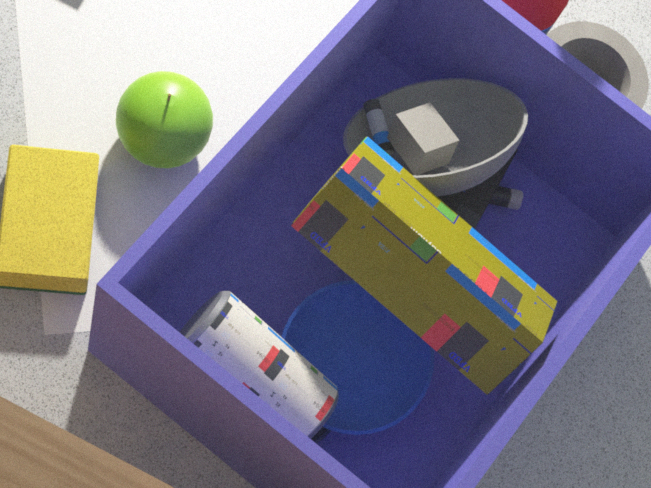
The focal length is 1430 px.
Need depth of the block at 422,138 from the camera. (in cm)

117.7 cm

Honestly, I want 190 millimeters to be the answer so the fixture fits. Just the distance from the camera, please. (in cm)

117.7 cm

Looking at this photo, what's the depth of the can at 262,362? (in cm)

107.2 cm

